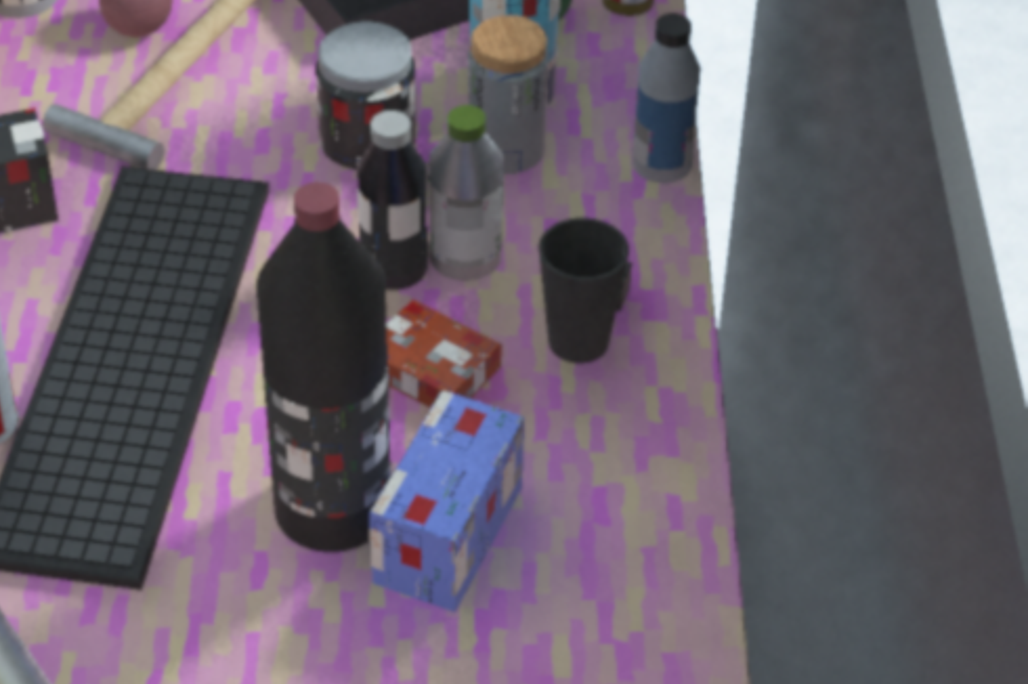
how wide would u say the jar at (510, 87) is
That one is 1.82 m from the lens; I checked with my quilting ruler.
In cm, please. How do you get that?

Distance from the camera = 182.0 cm (given)
Opposite edges: (468, 94), (546, 94)
Size in the image = 546 - 468 = 78 px
Focal length ≈ 2320 px
Real size = distance from the camera × size in the image / focal length = 182.0 × 78 / 2320 = 6.1 cm
